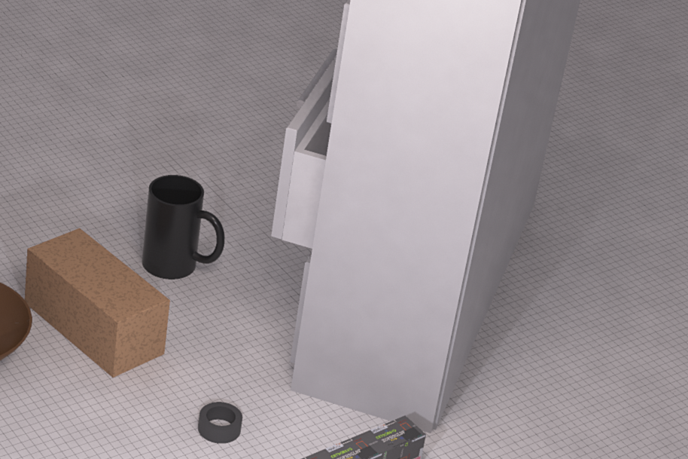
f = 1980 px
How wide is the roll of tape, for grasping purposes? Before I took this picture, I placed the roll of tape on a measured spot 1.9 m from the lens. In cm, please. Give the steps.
Depth = 190.0 cm, as given
Opposite edges: (199, 419), (241, 425)
Size in pixels = √((241 − 199)² + (425 − 419)²) = 42 px
Actual size = depth × size in pixels ÷ focal length = 190.0 × 42 ÷ 1980 = 4.0 cm
